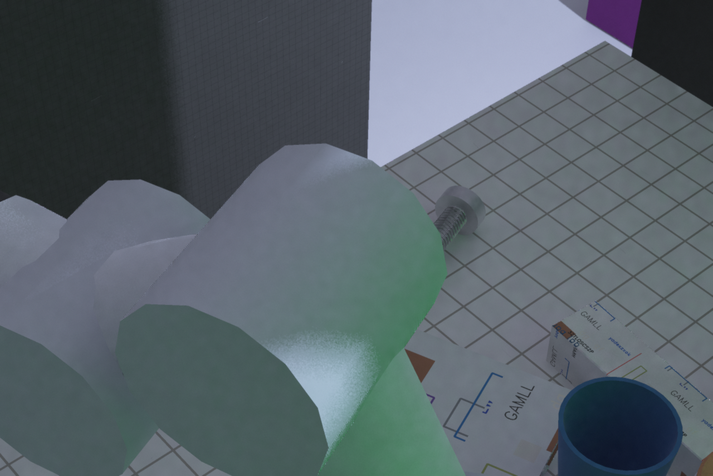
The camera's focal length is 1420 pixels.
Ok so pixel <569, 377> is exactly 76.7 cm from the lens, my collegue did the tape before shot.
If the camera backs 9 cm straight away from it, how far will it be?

That comes to 85.7 cm.

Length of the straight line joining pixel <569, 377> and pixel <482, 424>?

I get 6.4 cm.

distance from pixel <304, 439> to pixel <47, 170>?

I get 67.6 cm.

